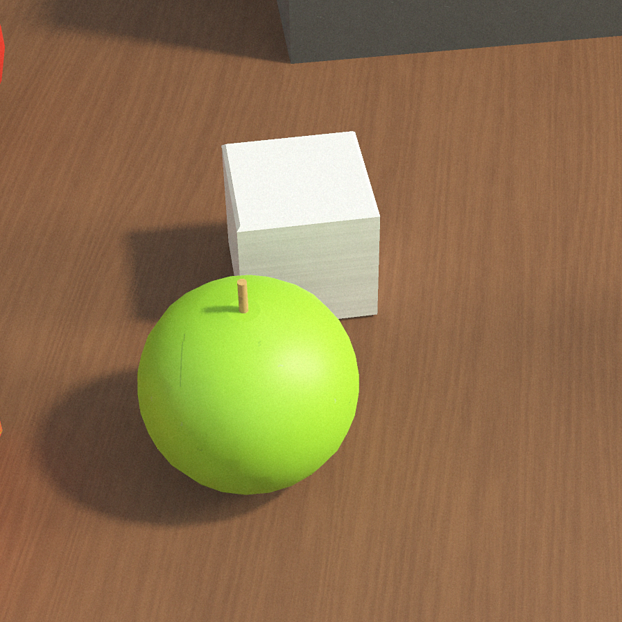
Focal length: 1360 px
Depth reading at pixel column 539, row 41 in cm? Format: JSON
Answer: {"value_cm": 55.3}
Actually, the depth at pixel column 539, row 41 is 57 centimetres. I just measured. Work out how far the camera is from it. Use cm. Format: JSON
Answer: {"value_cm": 57}
